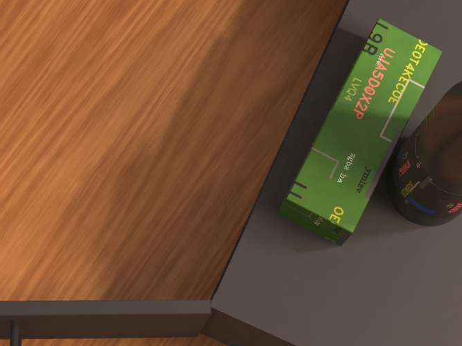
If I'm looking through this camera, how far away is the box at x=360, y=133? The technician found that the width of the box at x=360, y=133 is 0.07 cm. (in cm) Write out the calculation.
0.07 cm can't be right, so I'll go by the picture.
Actual size ≈ 7.1 cm
Edges: (327, 115), (393, 149)
Size in pixels = √((393 − 327)² + (149 − 115)²) = 74 px
Focal length ≈ 1630 px
Distance = focal length × actual size ÷ size in pixels = 1630 × 7.1 ÷ 74 = 156.4 cm
